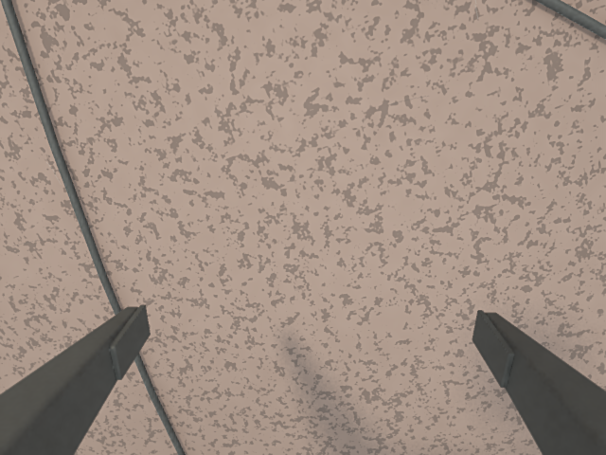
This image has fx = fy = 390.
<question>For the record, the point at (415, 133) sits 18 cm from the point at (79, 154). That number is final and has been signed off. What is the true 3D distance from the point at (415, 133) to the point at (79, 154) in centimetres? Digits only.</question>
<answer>18</answer>
